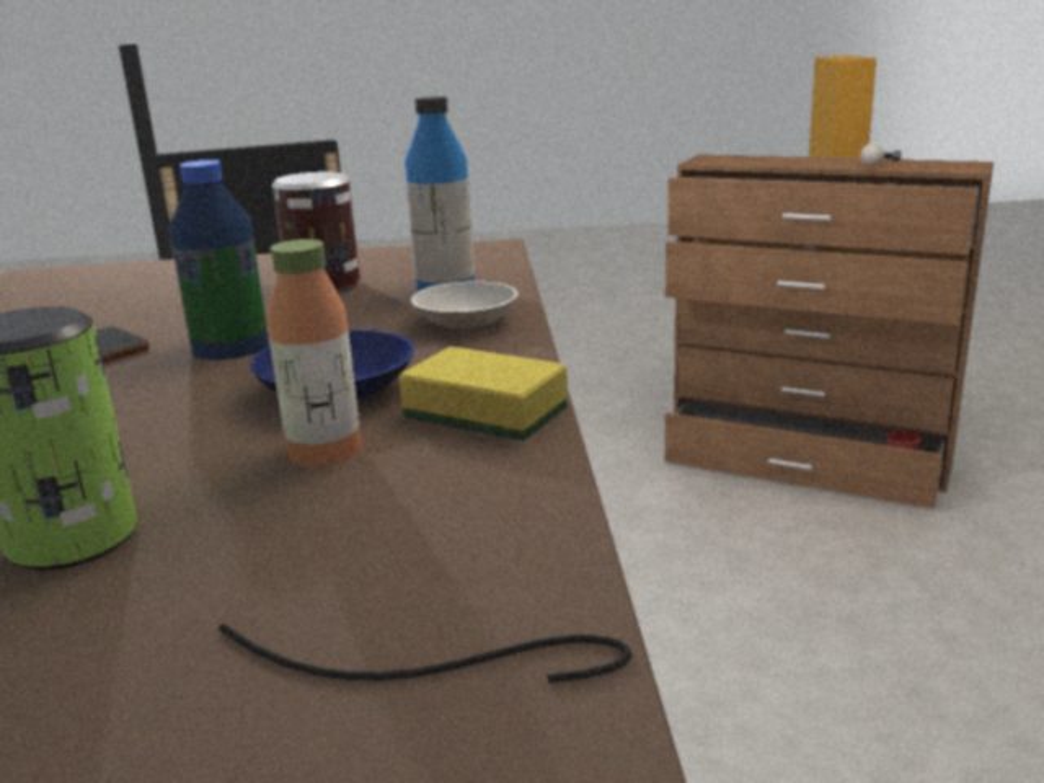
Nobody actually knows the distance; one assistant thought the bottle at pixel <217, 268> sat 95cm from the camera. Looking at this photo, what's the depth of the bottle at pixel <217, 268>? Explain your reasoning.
Physical span ≈ 15.4 cm
Endpoints: (199, 162), (230, 357)
Span in pixels = sqrt((230 - 199)^2 + (357 - 162)^2) = 197 px
Focal length ≈ 950 px
Depth = focal length * physical span / span in pixels = 950 * 15.4 / 197 = 74.3 cm
